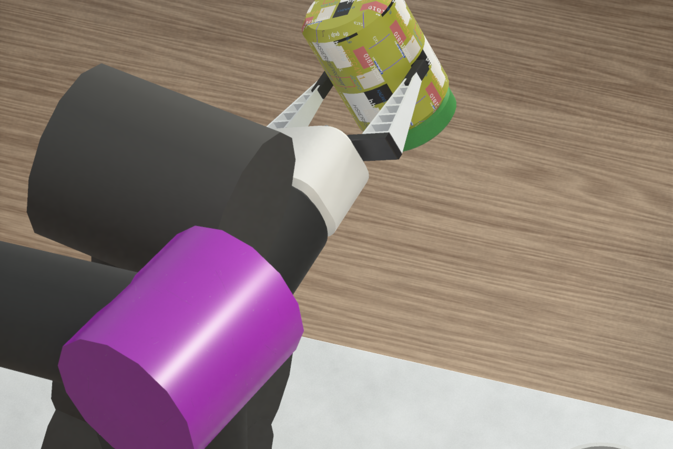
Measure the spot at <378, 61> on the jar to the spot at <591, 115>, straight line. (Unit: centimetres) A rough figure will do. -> My estimate is 148 cm.
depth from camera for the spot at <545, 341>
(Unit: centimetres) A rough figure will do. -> Depth: 269 cm.
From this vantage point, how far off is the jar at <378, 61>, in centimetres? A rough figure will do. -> It's about 150 cm away.
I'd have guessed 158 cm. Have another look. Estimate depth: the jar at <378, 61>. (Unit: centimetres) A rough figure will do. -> 150 cm, roughly.
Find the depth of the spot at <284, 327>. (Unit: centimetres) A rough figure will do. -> Estimated at 104 cm.
